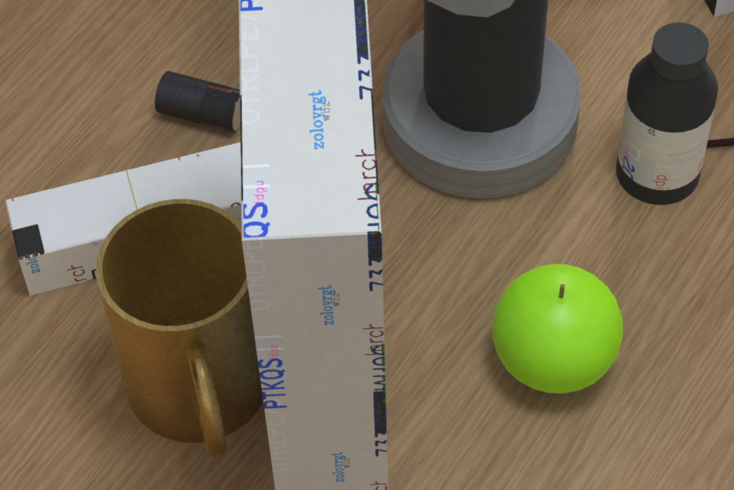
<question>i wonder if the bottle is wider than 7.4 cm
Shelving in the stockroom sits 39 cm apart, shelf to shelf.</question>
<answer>no</answer>
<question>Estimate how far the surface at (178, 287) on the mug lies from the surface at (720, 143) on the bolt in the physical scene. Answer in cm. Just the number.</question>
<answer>33.6</answer>
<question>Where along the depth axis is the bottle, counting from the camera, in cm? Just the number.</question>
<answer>103.5</answer>
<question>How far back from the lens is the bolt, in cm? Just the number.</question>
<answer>112</answer>
